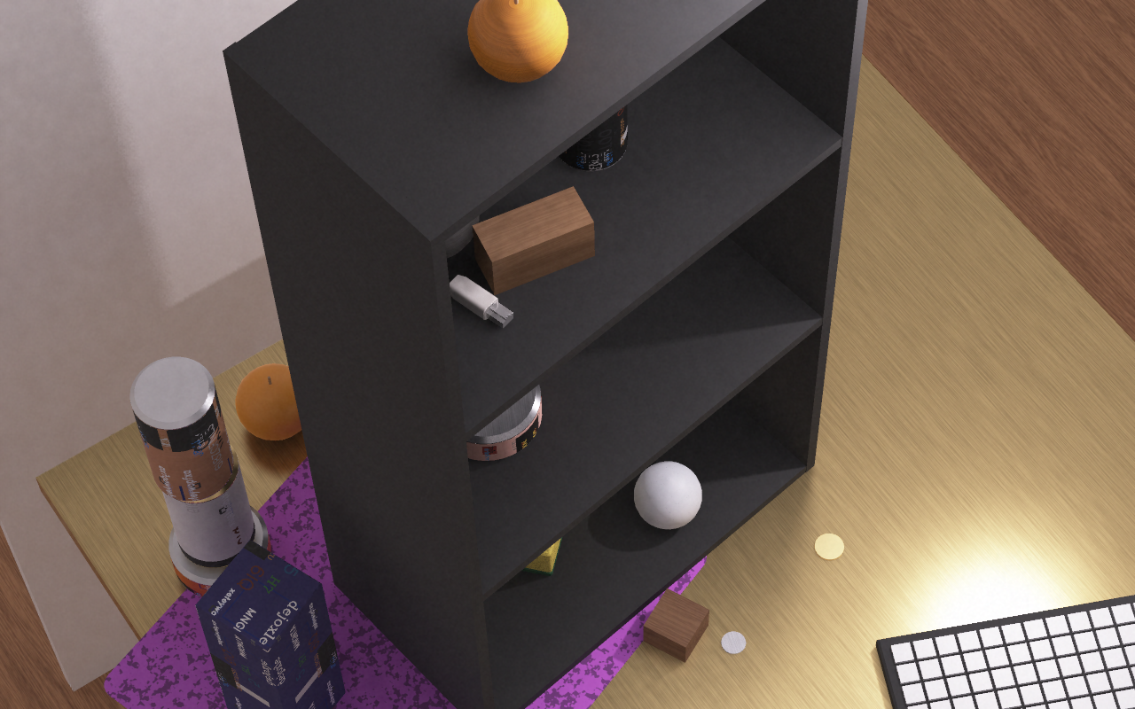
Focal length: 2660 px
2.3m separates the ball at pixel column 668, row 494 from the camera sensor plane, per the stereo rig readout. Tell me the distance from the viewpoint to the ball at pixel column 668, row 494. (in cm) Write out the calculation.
Depth ≈ 230.0 cm (as stated)
There's nothing to calculate: the depth is 230.0 cm.
